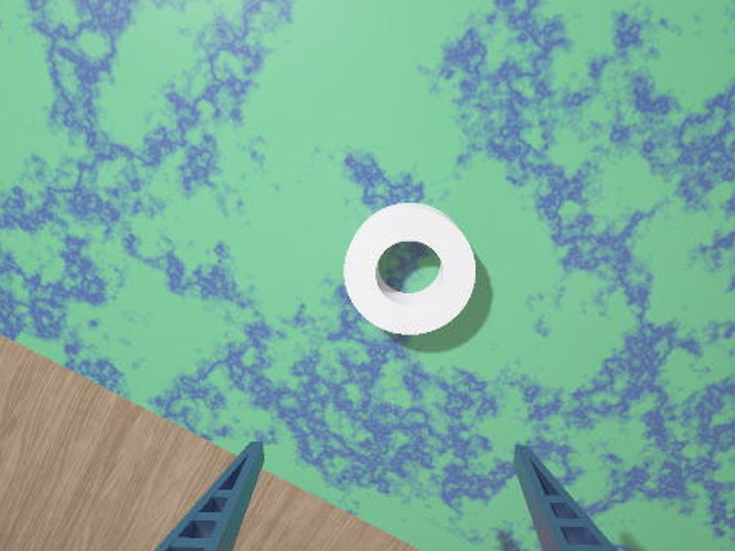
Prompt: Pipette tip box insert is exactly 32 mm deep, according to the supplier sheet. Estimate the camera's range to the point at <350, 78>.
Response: Roughly 212 mm

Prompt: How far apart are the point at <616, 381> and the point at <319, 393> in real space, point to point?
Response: Roughly 161 mm

